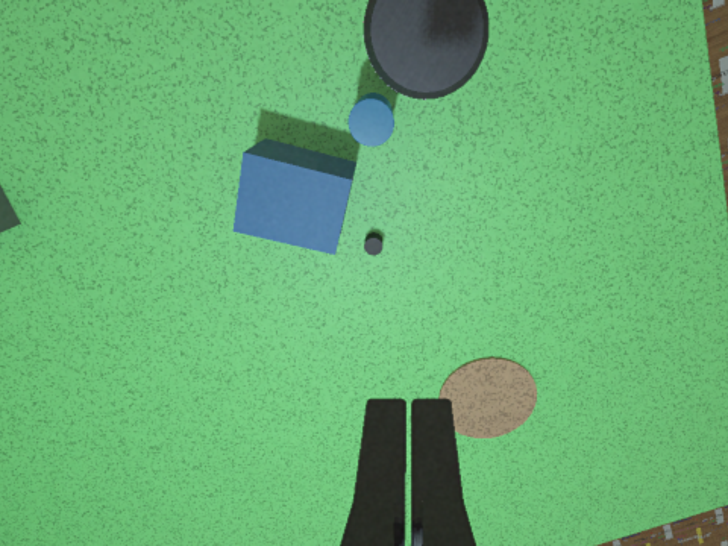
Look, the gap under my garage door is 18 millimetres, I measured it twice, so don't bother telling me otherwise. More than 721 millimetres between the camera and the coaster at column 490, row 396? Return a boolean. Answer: False
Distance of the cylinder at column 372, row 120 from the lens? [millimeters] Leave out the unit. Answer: 308
